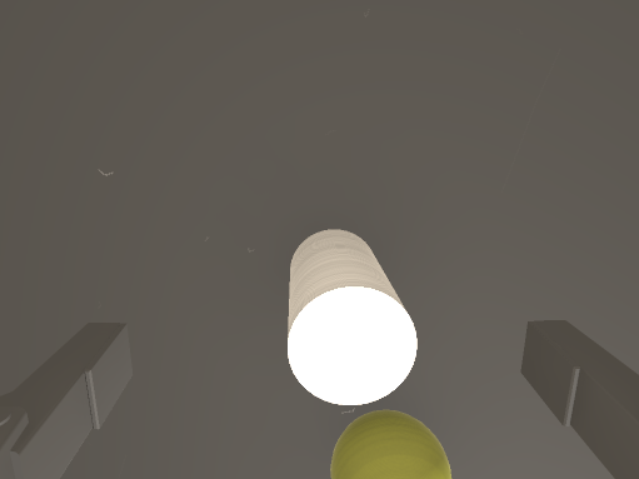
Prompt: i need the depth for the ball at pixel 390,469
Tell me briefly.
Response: I'd say 0.138 meters.

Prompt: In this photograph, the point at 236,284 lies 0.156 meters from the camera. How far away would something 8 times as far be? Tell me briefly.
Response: It works out to 1.248 meters.

